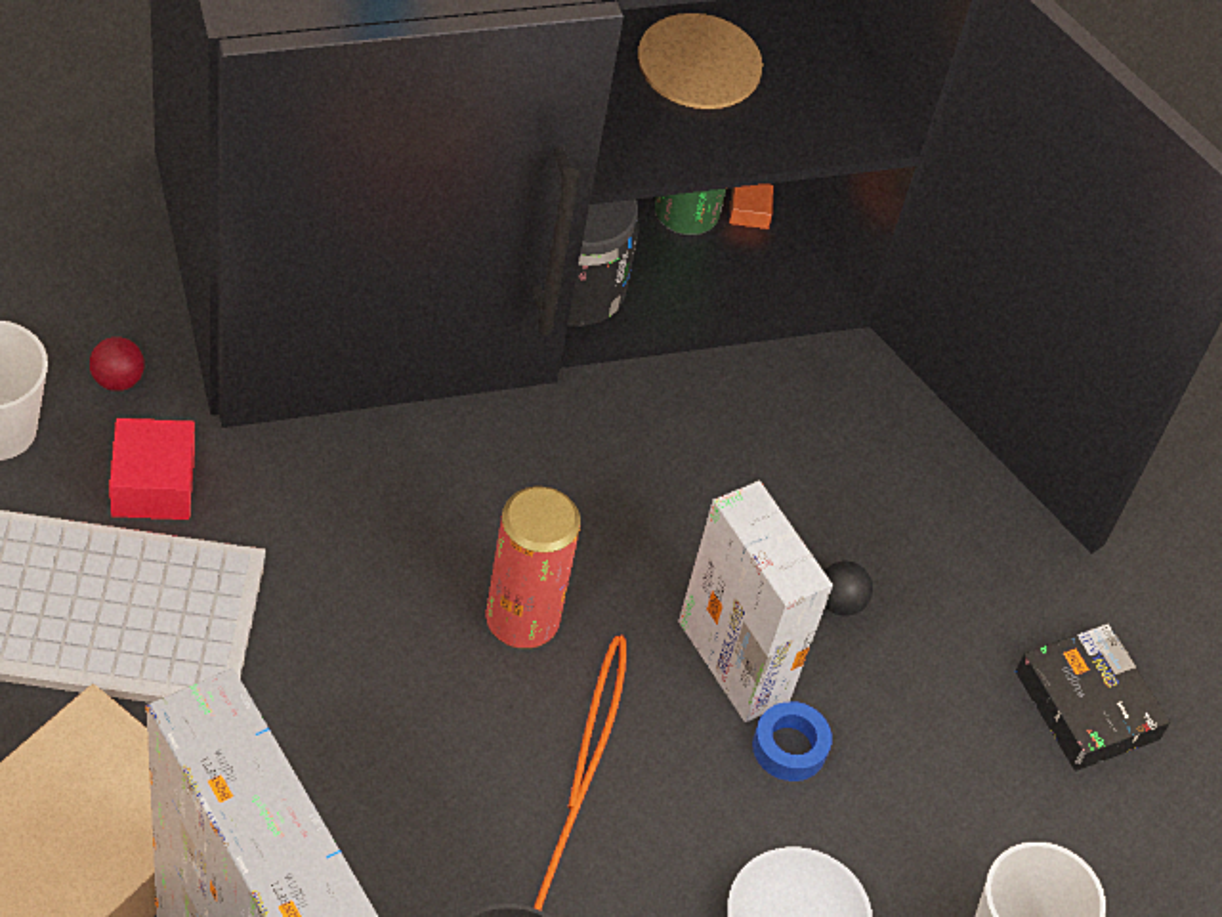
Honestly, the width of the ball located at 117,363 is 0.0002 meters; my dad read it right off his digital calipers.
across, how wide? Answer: I think there's been a mix-up: it looks like 0.04 meters, not 0.0002 meters.
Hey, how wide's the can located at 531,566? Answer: It's about 0.05 meters across.
